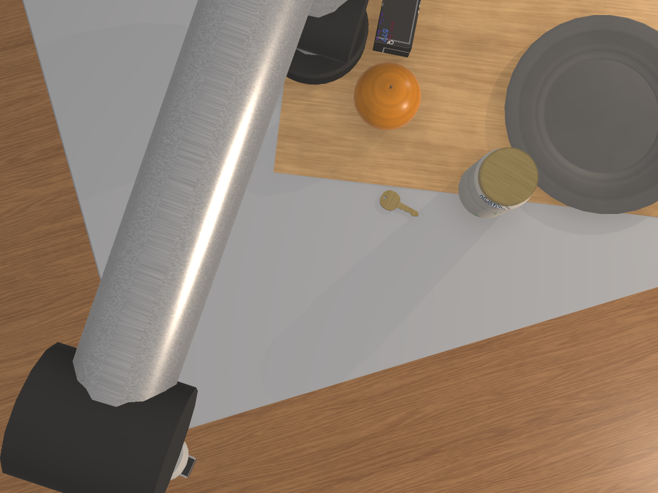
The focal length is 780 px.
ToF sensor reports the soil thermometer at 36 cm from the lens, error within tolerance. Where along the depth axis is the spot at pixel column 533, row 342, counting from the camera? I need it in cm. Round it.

Relative to the camera, the spot at pixel column 533, row 342 sits at a depth of 175 cm.

